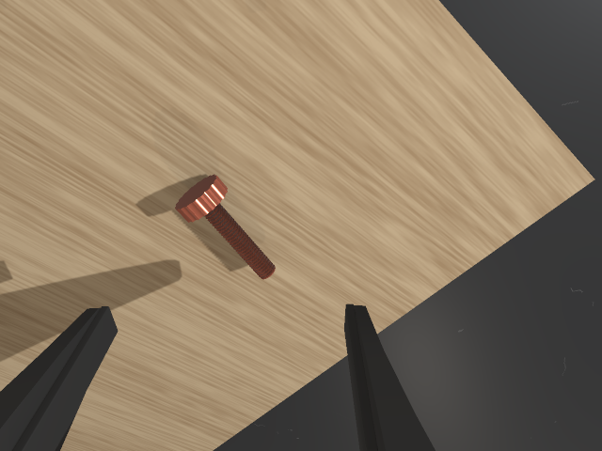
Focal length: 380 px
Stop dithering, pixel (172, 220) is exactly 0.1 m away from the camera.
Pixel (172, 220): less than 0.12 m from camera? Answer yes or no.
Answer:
Yes
